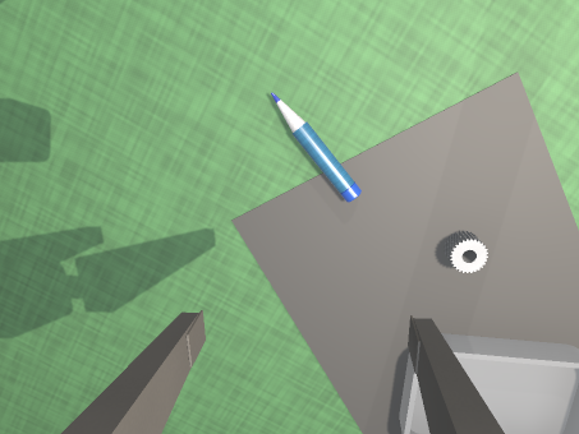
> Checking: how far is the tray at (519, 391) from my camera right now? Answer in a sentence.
Its depth is about 15.5in.
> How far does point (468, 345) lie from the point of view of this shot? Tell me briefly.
Close to 14.6in.
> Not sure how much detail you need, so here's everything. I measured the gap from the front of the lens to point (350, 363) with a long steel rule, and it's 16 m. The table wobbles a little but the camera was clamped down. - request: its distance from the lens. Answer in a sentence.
16 m can't be right. It looks like about 16.2in.
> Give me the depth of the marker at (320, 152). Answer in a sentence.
It's roughly 13.3in from the lens.
